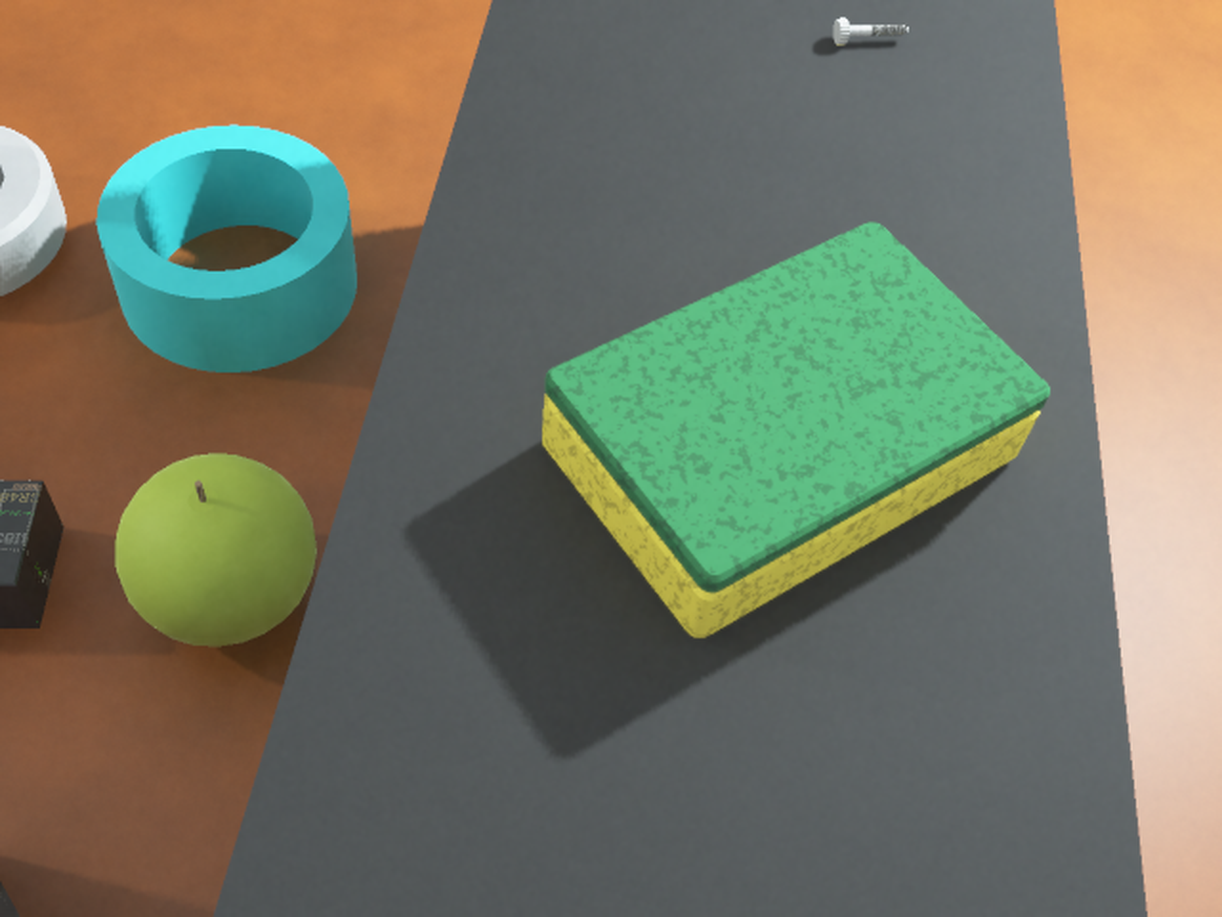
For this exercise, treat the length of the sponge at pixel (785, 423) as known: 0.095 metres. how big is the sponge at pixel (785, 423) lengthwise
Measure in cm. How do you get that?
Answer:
True size = 9.5 cm (from the question)
No estimate is needed, so the answer is 9.5 cm.
